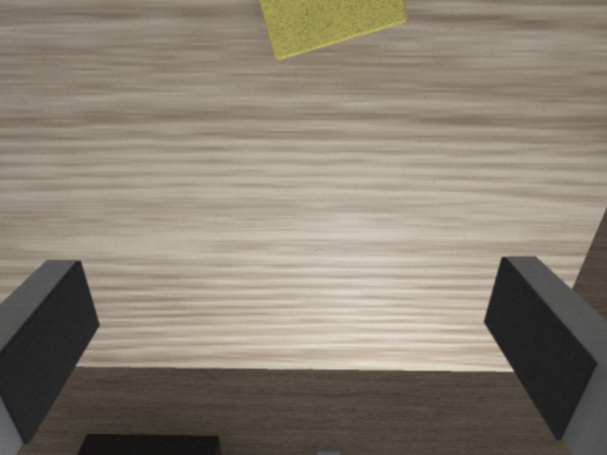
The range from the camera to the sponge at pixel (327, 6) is 10.6 inches.
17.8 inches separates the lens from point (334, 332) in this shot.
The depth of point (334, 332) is 17.8 inches.
